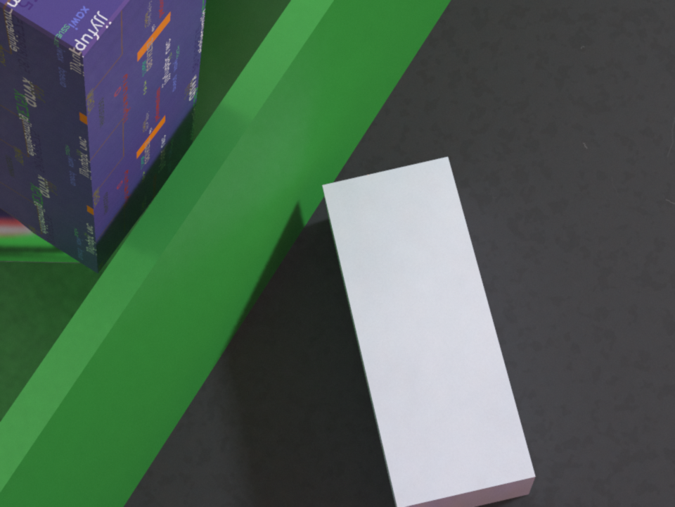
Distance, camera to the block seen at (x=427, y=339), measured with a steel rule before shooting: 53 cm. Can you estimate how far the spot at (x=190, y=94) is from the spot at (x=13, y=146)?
7.1 cm.

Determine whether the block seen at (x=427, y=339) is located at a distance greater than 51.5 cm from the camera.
Yes.

